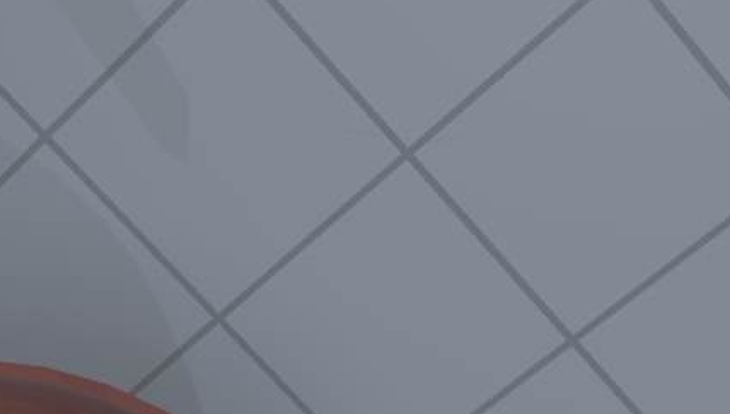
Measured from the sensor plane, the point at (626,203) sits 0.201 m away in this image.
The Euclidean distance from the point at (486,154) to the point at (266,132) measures 0.048 m.
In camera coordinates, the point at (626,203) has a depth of 0.201 m.
